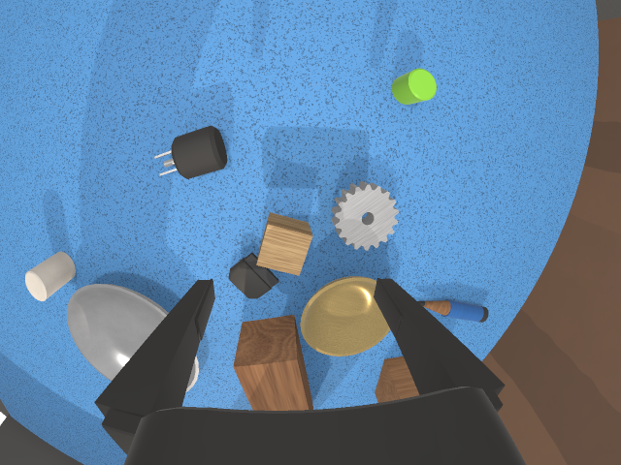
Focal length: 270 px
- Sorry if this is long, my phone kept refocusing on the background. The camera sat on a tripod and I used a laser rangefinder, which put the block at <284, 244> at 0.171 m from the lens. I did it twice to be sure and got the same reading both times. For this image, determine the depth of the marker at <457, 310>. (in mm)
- 224 millimetres
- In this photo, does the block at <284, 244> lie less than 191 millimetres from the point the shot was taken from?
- yes
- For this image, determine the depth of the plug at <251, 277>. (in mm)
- 199 millimetres
